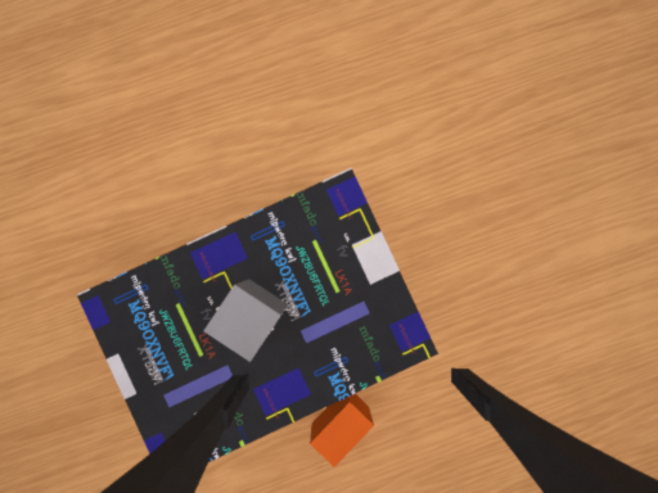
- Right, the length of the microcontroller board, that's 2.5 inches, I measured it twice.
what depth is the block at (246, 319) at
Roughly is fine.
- 6 inches
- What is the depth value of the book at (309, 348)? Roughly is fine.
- 7 inches
